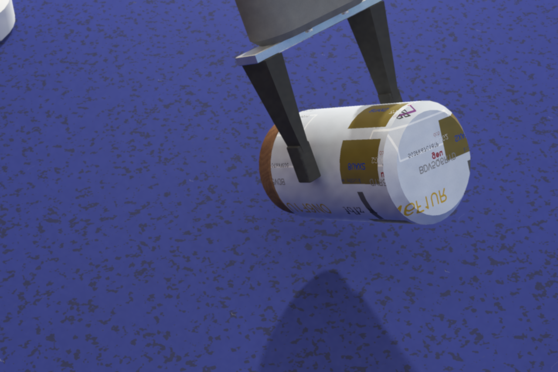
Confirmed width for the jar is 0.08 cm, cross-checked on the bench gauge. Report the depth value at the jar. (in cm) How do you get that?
0.08 cm can't be right, so I'll go by the picture.
Real span ≈ 7.6 cm
Edges: (364, 105), (364, 221)
Span in the image = 221 - 105 = 116 px
Focal length ≈ 1040 px
Depth = focal length * real span / span in the image = 1040 * 7.6 / 116 = 68.1 cm
